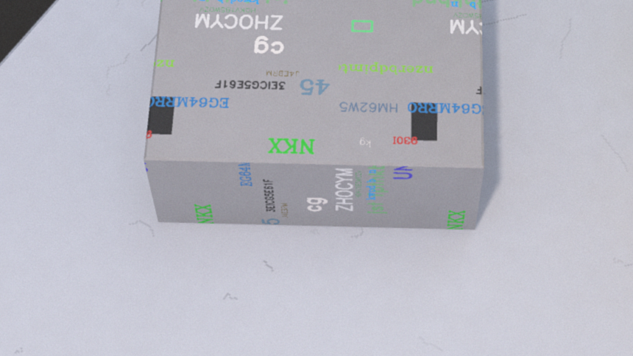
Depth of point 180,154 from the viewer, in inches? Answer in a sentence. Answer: That's 18.8 inches.
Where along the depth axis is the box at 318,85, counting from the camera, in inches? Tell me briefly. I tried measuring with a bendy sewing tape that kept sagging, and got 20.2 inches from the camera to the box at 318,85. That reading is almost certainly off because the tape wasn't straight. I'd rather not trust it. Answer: Maybe 19.2 inches.
